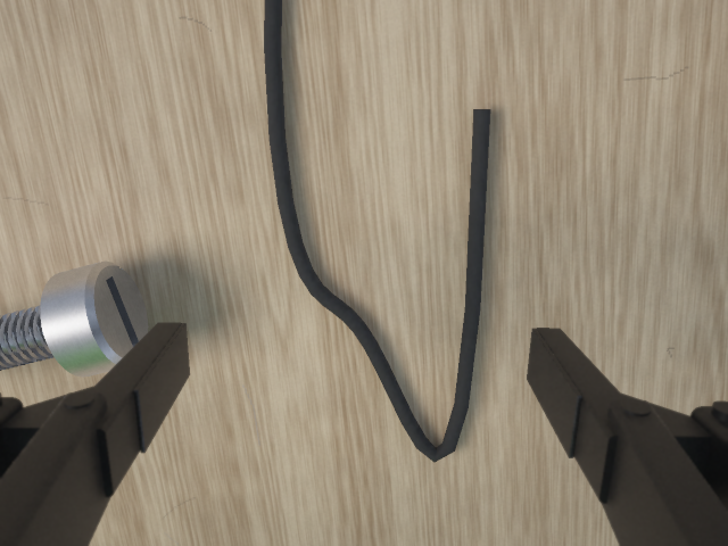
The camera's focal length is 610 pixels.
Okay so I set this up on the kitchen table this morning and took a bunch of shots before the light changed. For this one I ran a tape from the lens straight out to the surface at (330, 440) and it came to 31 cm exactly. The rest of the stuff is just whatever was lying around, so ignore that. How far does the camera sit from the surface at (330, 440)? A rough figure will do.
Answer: 31 cm
